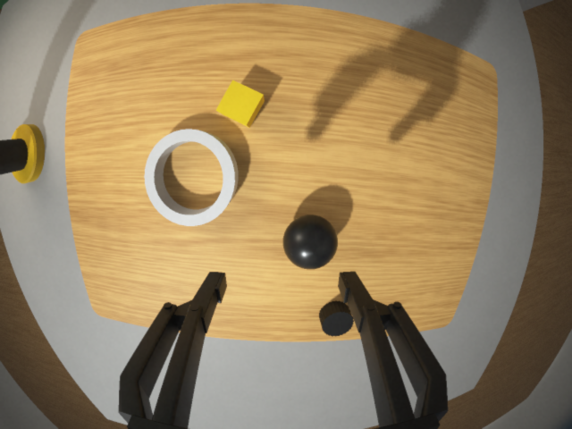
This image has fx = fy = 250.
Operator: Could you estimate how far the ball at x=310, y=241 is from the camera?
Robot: Roughly 22.8 centimetres from the viewpoint.
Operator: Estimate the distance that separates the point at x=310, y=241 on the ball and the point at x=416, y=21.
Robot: Close to 30.2 centimetres.
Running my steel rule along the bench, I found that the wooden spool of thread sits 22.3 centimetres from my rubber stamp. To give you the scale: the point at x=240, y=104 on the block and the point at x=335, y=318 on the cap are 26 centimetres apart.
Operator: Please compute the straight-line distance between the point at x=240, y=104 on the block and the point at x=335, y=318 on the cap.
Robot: It's 26 centimetres, as stated.
